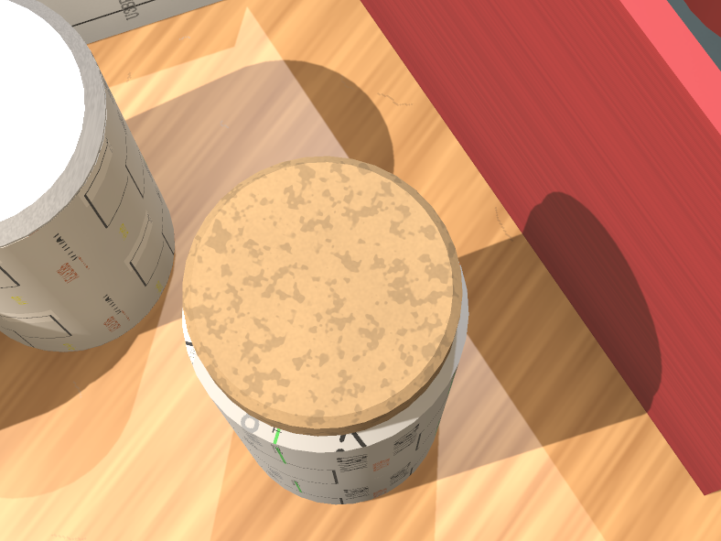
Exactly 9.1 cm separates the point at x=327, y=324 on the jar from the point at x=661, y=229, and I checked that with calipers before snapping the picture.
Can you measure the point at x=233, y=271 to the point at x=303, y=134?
17.3 cm
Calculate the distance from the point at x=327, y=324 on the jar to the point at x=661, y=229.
9.1 cm
